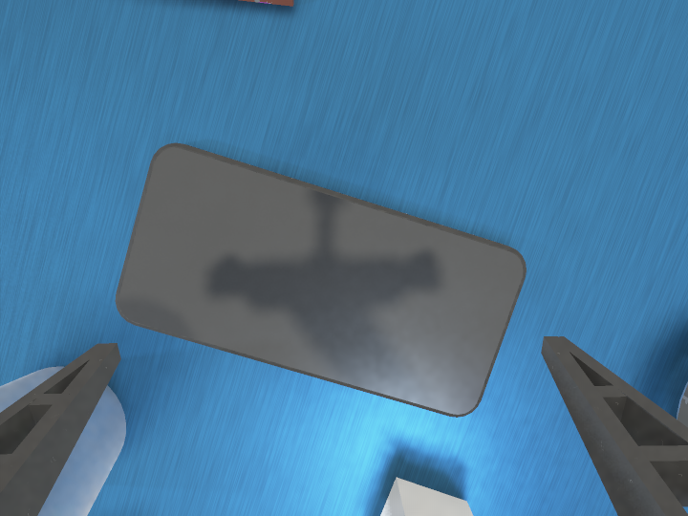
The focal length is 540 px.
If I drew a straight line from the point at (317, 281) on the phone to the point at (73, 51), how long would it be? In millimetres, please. 130
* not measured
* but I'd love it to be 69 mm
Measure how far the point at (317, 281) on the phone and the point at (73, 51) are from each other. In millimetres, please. 130
